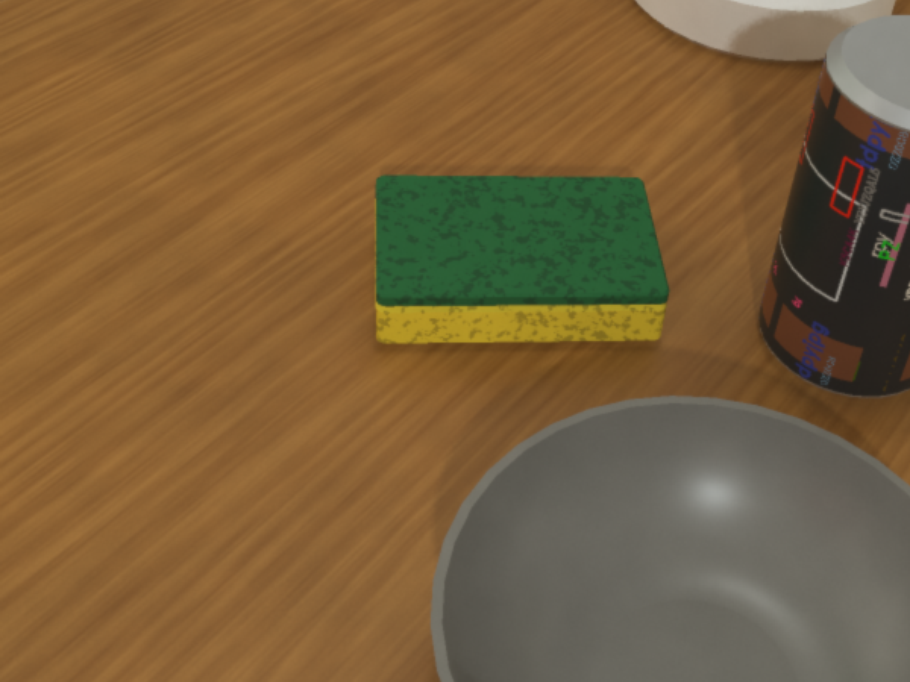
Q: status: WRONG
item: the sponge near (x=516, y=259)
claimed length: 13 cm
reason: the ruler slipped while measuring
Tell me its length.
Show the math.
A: Depth: about 47.9 cm
Edge pixels: (376, 259), (662, 259)
Size in pixels = 662 - 376 = 286 px
Focal length: about 1350 px
Physical size = depth * size in pixels / focal length = 47.9 * 286 / 1350 = 10.1 cm
